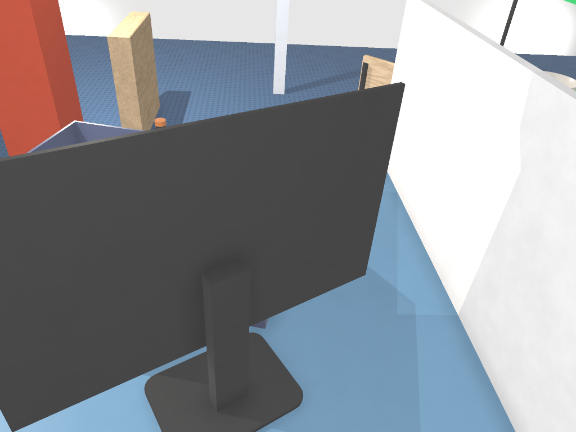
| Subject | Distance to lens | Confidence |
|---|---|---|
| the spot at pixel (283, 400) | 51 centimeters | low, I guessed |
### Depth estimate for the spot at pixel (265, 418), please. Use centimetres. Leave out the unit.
70.9

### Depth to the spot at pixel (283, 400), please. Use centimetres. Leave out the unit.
73.6

